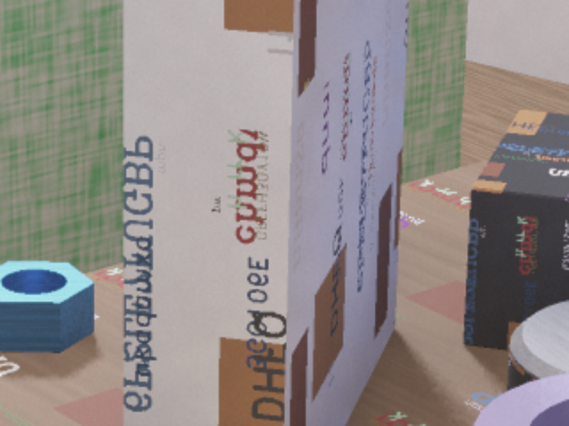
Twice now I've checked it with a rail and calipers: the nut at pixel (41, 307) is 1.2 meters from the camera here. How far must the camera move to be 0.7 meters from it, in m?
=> 0.5 meters
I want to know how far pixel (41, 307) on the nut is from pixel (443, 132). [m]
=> 0.77 meters
